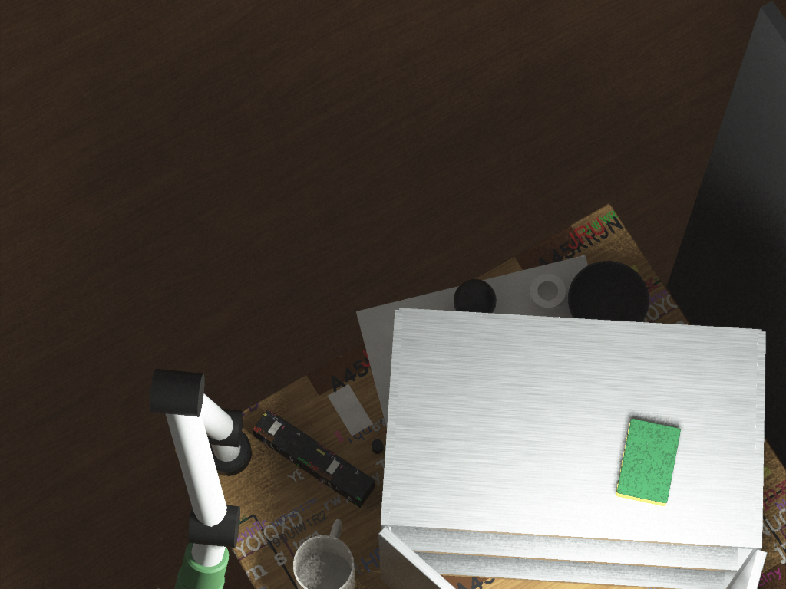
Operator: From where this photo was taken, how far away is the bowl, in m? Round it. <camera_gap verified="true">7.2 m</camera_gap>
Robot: 7.2 m.
